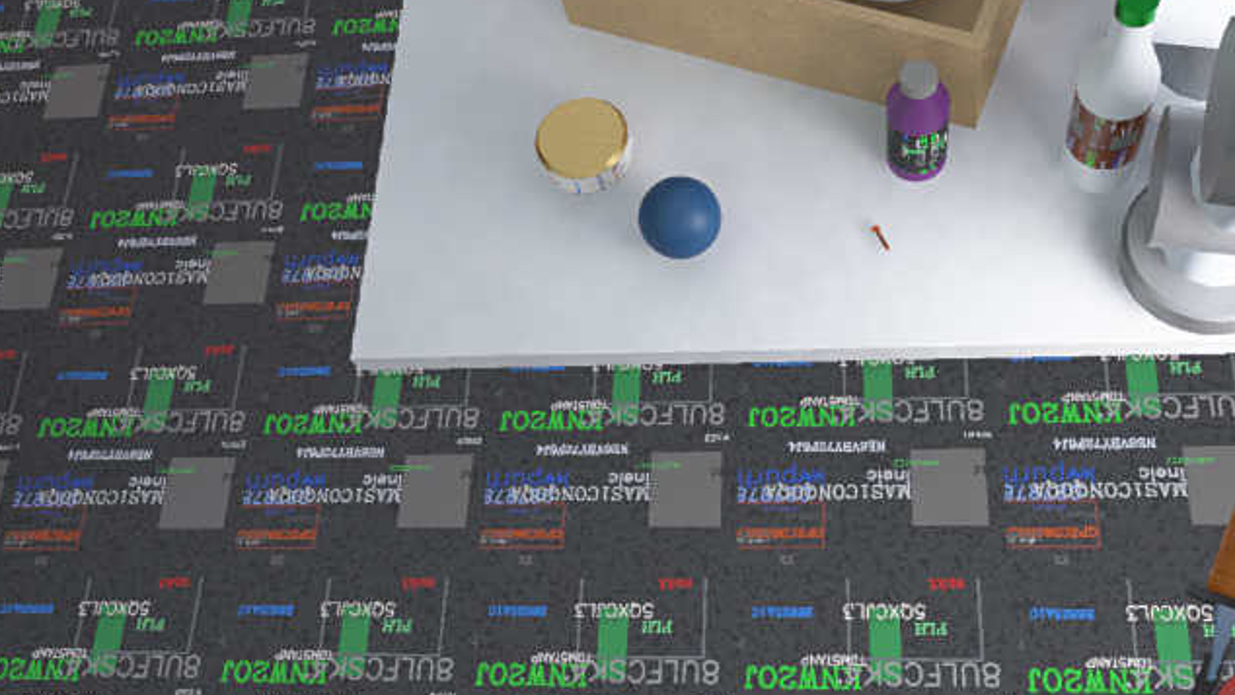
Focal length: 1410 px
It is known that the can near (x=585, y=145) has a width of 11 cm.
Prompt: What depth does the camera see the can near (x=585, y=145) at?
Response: About 169 cm.

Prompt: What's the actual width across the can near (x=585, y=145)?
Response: 11 cm.

